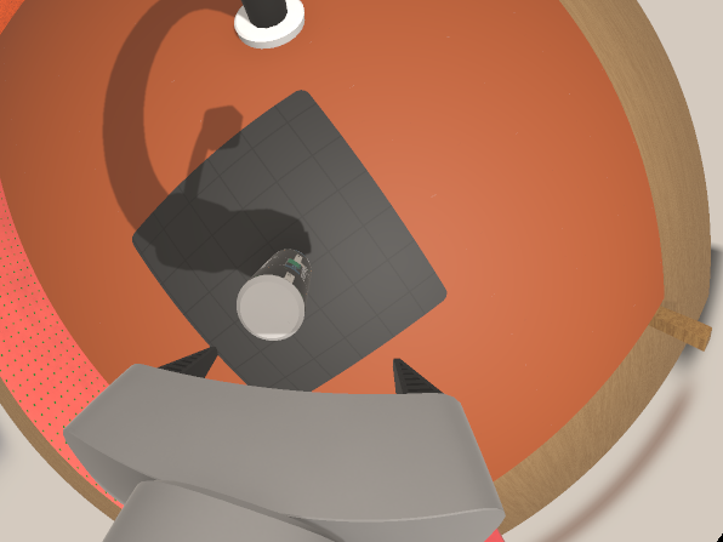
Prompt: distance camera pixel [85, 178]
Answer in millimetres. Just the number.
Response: 256

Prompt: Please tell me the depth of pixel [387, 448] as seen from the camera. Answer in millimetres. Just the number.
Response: 67

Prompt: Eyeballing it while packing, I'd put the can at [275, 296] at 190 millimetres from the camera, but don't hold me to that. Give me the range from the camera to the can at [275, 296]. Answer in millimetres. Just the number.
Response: 197

